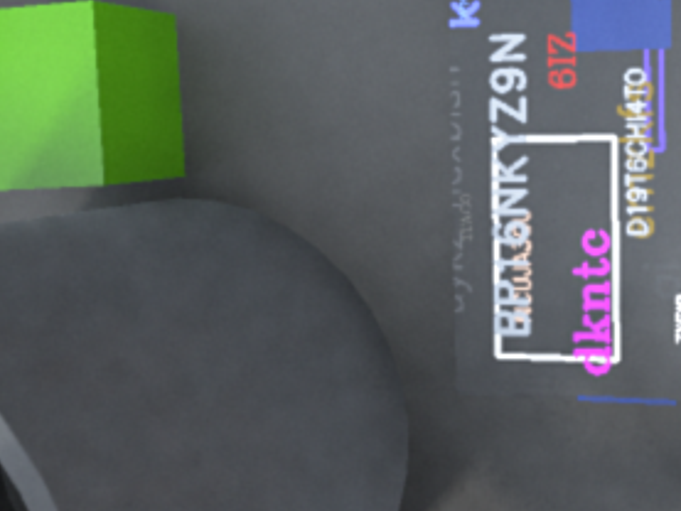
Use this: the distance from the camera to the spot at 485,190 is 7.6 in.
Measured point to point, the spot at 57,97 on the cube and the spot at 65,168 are 0.4 in apart.
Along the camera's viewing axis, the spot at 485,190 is 7.6 in out.
